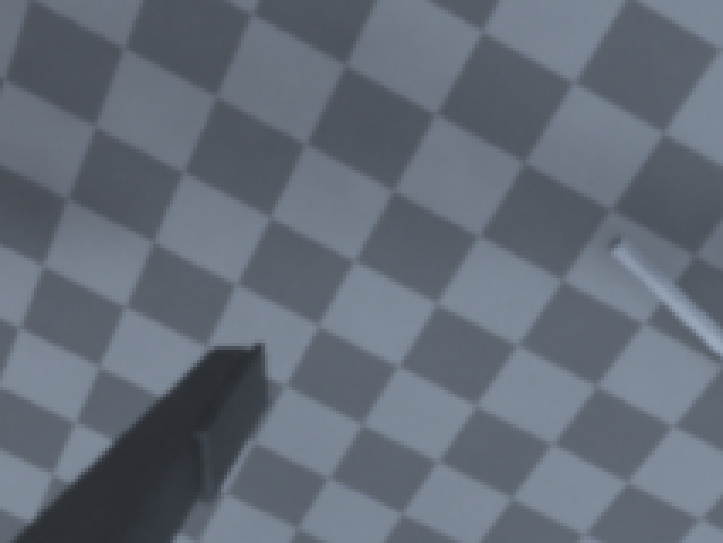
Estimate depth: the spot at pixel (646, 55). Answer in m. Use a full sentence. In camera coordinates, the spot at pixel (646, 55) has a depth of 0.132 m.
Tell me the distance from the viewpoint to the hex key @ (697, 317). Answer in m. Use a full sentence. The distance from the camera to the hex key @ (697, 317) is 0.151 m.
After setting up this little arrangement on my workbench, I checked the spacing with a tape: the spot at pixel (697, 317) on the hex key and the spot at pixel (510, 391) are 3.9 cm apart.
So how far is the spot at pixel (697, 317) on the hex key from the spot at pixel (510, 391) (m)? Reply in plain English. Straight-line distance, the spot at pixel (697, 317) on the hex key to the spot at pixel (510, 391): 0.039 m.
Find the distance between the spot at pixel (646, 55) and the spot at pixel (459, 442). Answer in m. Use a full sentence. The vector from the spot at pixel (646, 55) to the spot at pixel (459, 442) has a length of 0.086 m.
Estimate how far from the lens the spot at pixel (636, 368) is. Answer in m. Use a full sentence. The range from the camera to the spot at pixel (636, 368) is 0.164 m.
